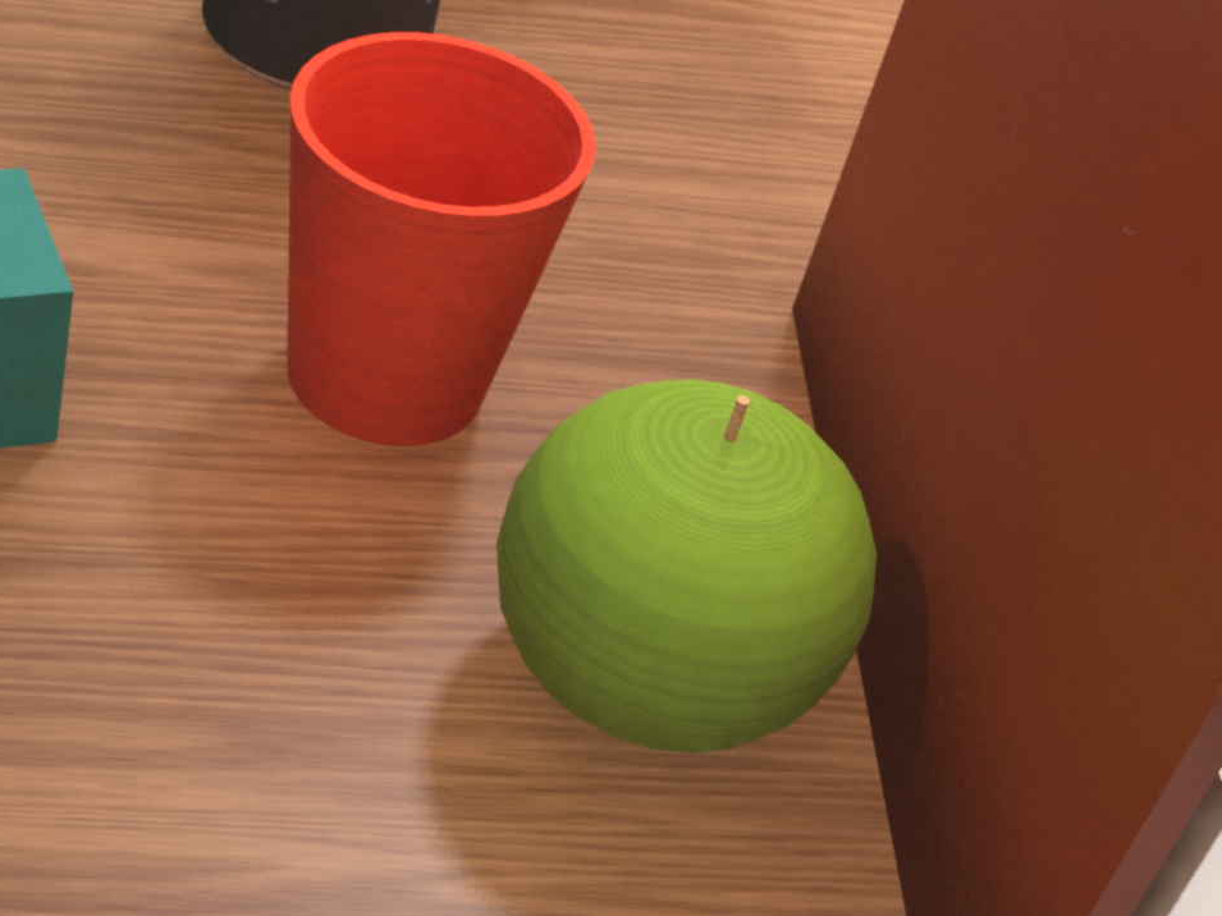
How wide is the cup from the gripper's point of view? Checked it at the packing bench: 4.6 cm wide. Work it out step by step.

Actual size ≈ 4.6 cm, as given
So the width is 4.6 cm.
